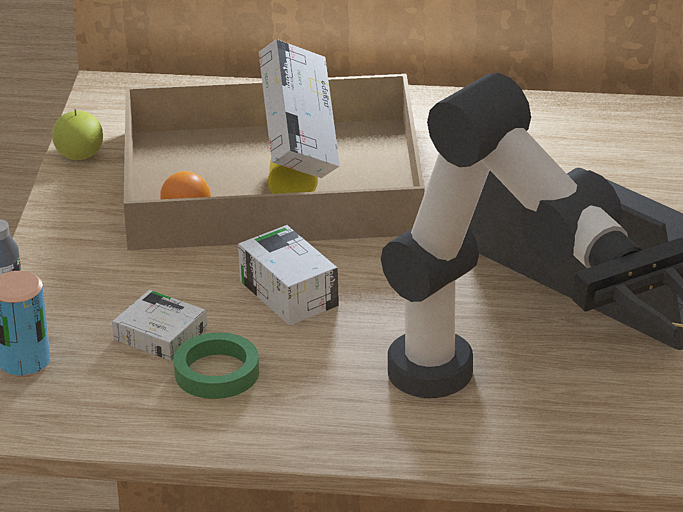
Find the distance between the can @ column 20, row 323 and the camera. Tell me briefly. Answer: I'd estimate 3.19 m.
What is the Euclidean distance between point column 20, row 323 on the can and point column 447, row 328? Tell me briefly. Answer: Looks like 0.53 m.
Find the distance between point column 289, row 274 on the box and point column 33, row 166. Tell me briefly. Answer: Looks like 2.12 m.
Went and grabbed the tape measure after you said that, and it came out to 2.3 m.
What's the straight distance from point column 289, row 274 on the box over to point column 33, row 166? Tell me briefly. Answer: It comes to 2.3 m.
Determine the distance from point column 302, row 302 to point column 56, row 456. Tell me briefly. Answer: I get 0.43 m.
